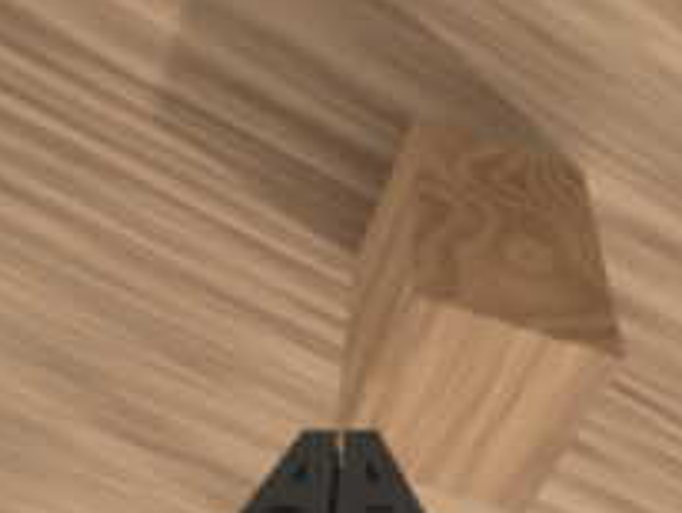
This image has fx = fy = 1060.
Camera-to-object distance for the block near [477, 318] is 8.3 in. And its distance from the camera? 8.3 in from the camera.
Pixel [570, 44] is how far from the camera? The depth is 9.8 in.
